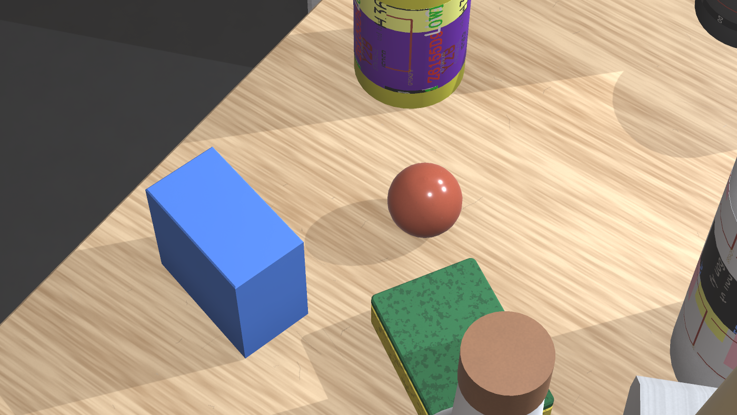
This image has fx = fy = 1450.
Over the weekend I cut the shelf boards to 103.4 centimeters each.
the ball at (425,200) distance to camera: 80.4 centimeters
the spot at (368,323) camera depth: 80.5 centimeters
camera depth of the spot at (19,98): 190.7 centimeters
